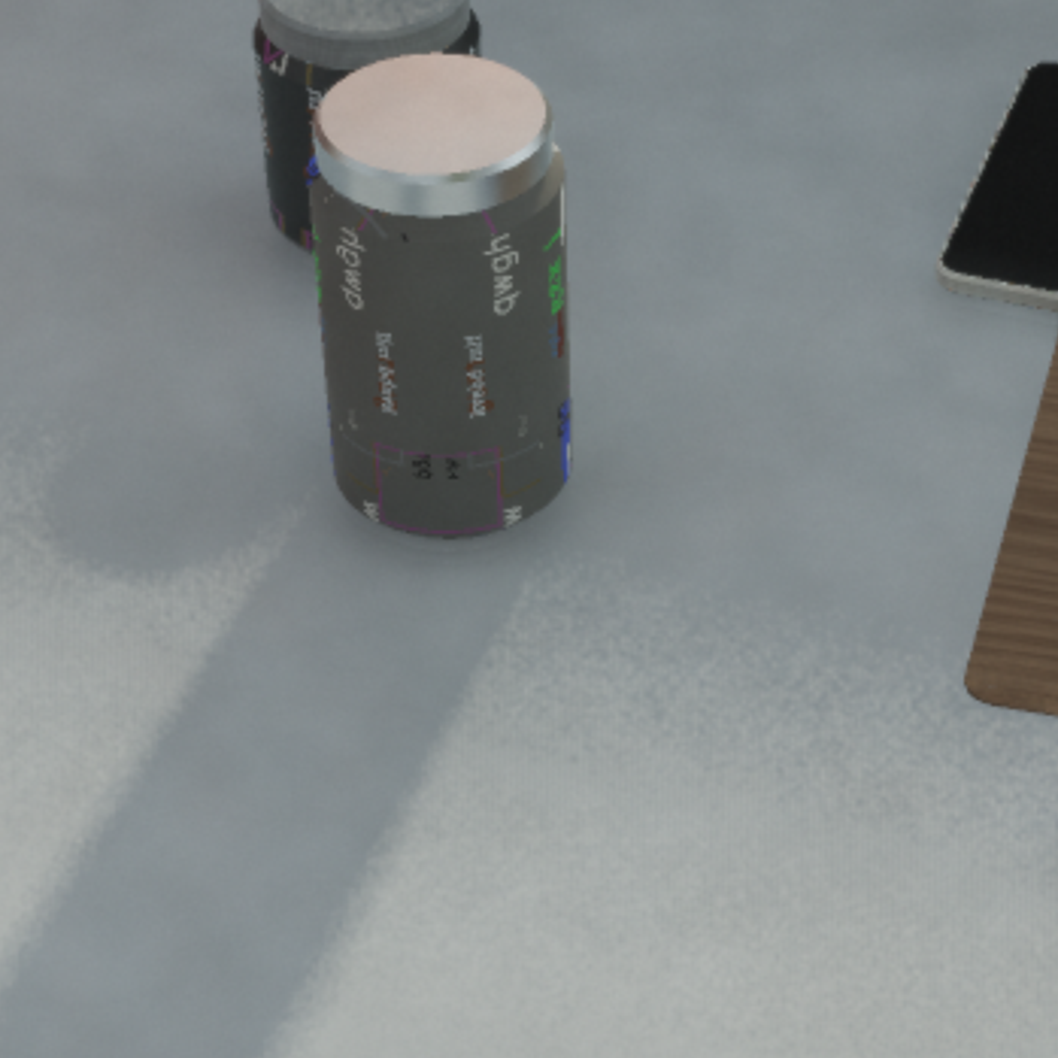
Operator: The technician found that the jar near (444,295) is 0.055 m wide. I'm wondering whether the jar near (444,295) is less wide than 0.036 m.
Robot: no
